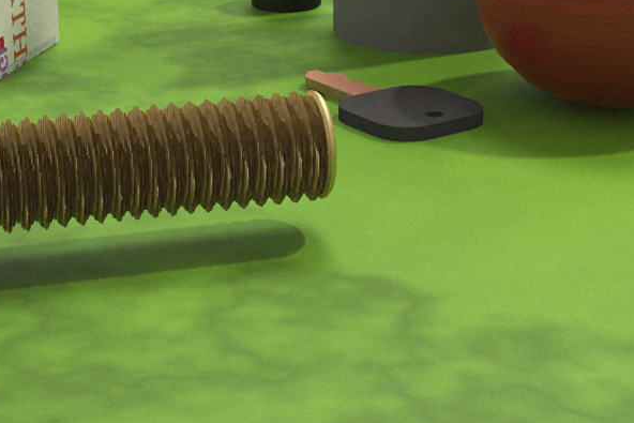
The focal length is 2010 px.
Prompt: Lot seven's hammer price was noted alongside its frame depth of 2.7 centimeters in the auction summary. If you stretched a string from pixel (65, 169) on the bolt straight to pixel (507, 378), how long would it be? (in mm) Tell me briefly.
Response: It's about 85 mm.

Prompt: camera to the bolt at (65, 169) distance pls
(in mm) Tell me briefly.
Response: The depth is 338 mm.

